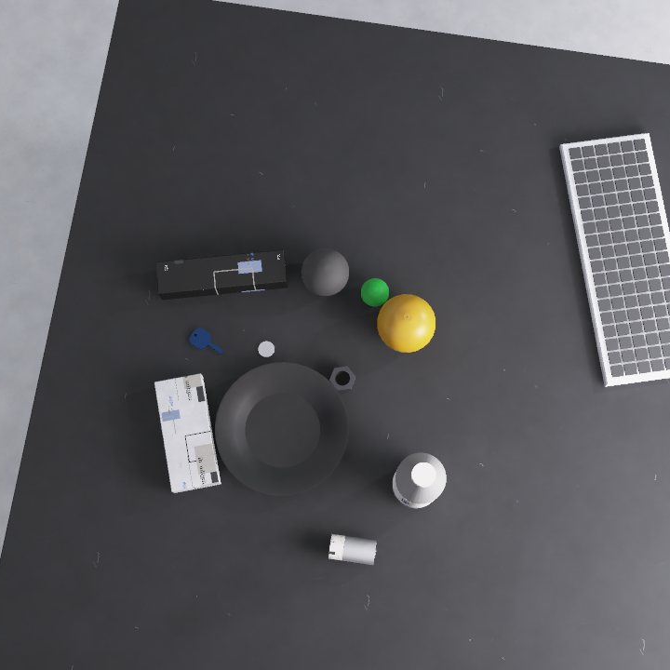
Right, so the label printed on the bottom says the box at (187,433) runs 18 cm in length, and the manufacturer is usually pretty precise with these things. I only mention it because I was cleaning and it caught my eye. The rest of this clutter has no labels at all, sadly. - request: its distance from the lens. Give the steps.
True span = 18.0 cm (given)
Edges: (178, 378), (196, 488)
Span in pixels = √((196 − 178)² + (488 − 378)²) = 111 px
Focal length ≈ 1140 px
Distance from the camera = focal length × true span / span in pixels = 1140 × 18.0 / 111 = 184.9 cm
